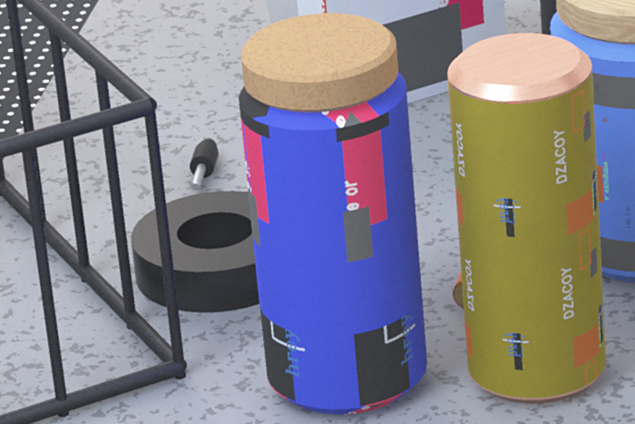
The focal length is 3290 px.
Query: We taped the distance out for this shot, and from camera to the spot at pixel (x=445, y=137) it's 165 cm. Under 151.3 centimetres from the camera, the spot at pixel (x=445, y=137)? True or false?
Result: false
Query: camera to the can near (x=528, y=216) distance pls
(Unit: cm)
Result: about 137 centimetres
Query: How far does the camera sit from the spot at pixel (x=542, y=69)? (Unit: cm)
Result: about 135.9 centimetres
